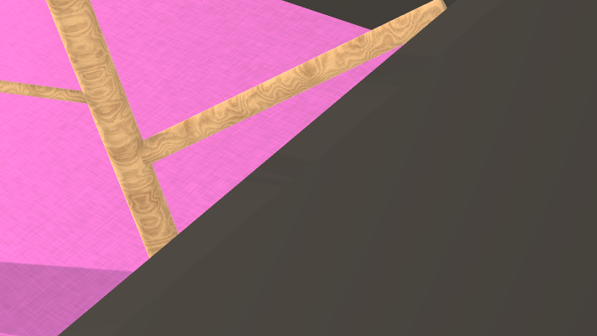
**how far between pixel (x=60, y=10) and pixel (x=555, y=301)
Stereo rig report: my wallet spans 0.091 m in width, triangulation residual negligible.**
0.321 m

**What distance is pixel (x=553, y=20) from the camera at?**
0.698 m

